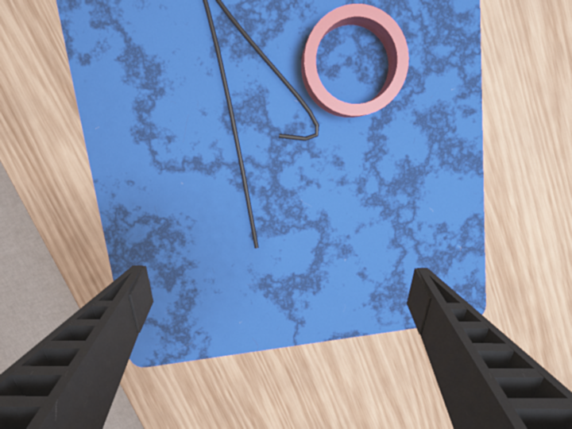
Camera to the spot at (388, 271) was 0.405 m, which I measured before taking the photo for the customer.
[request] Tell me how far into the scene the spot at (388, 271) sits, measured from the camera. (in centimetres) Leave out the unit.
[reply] 40.5
